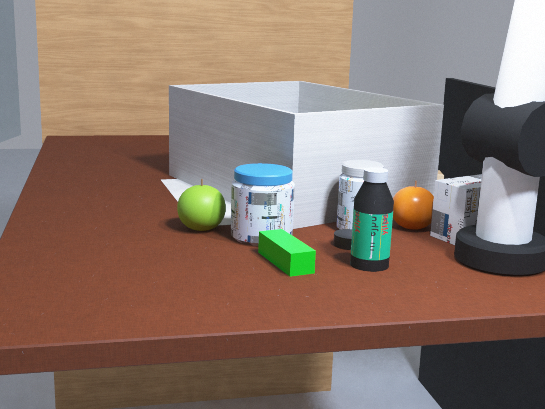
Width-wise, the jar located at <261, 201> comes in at 85 mm.
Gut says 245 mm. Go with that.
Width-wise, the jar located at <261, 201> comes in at 85 mm.
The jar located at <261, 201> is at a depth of 984 mm.
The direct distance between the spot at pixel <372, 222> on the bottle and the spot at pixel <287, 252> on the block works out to 111 mm.
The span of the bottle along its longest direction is 130 mm.
